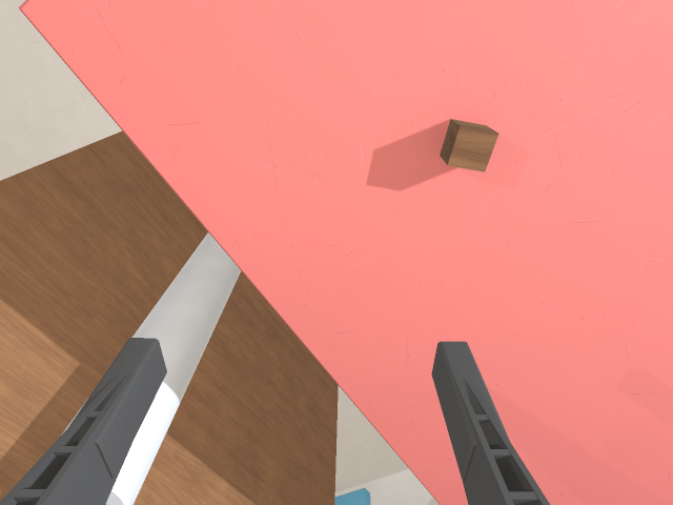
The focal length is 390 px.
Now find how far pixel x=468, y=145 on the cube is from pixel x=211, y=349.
0.665 m
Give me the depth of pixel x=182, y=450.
0.573 m
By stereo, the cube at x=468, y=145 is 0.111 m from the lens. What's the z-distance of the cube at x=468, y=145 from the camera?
0.111 m
